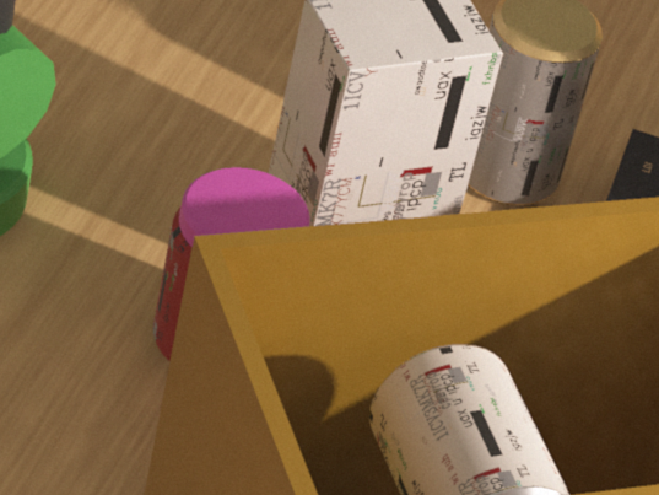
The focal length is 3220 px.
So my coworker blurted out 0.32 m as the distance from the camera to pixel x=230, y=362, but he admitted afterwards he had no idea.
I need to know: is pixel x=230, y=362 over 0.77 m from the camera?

Yes.

